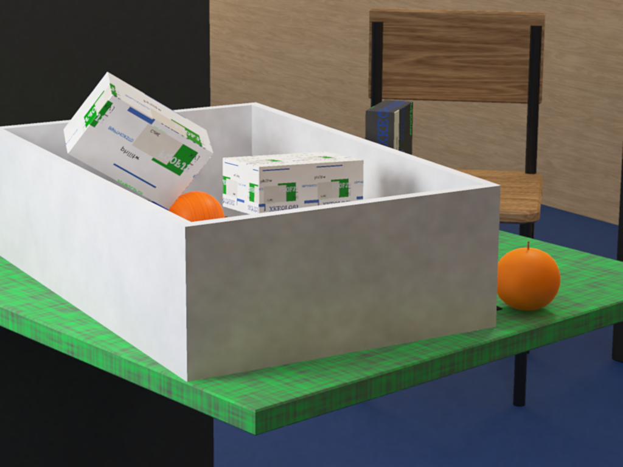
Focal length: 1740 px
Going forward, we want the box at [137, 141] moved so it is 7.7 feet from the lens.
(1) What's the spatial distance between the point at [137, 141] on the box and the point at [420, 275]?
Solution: 1.6 feet
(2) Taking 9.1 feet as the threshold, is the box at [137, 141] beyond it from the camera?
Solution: no
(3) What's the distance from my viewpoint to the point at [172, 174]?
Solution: 7.6 feet
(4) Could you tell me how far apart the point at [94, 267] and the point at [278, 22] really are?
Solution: 16.4 feet
